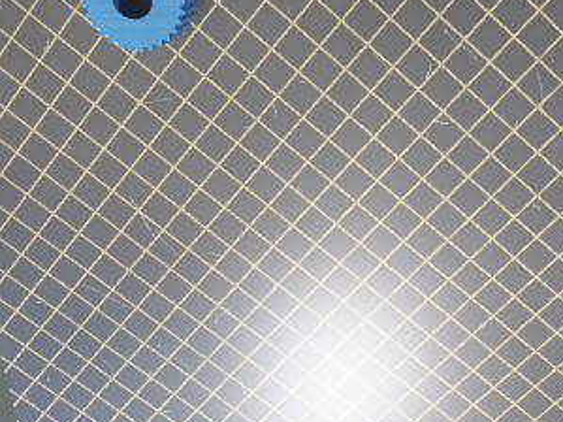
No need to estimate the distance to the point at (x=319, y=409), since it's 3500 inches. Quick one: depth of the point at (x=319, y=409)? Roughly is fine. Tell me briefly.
About 14 inches, going by the photo. Is 3500 inches a typo?

